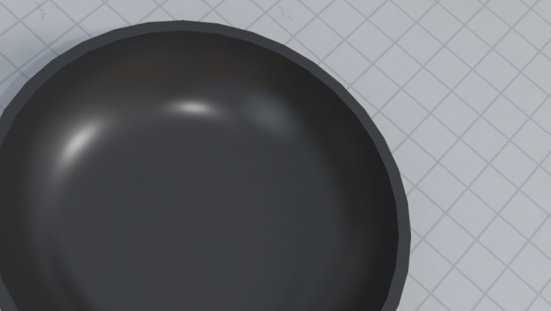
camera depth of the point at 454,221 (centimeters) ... 27
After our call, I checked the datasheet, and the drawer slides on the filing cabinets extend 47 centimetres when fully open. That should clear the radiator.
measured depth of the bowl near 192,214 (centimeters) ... 25
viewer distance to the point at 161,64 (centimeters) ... 25
